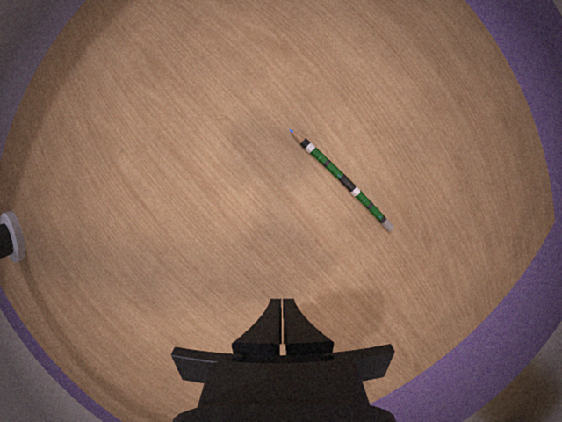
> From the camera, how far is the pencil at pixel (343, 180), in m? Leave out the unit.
0.176
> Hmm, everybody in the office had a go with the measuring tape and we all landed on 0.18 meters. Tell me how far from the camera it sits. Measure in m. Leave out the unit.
0.18
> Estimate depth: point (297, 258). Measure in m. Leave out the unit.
0.201
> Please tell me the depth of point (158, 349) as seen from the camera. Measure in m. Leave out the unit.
0.232
